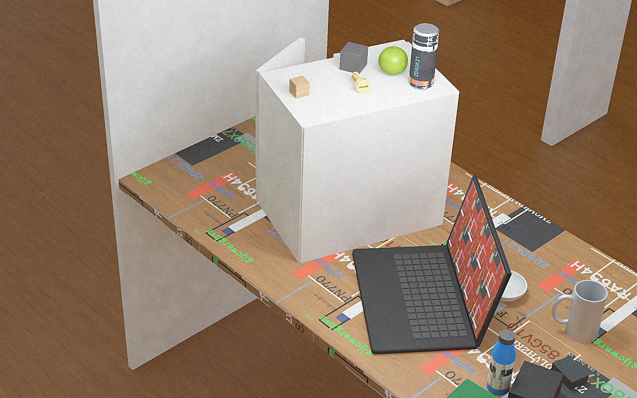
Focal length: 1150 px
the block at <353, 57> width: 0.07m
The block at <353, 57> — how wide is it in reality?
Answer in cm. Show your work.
Real span ≈ 7.0 cm (from the question)
There's nothing to calculate: the width is 7.0 cm.
